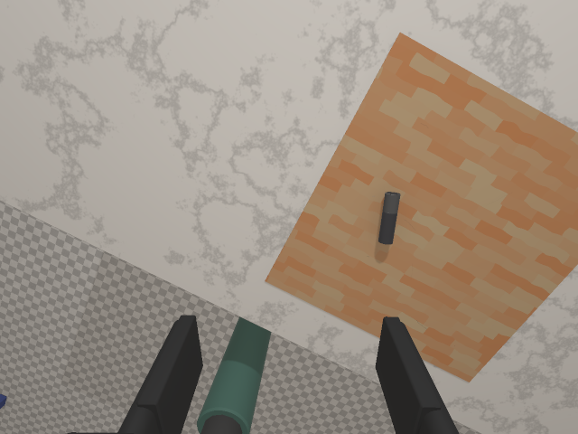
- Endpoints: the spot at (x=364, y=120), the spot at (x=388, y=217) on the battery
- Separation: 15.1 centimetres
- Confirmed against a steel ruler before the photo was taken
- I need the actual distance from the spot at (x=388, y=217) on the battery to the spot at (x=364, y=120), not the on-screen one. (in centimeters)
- 15.1 centimetres
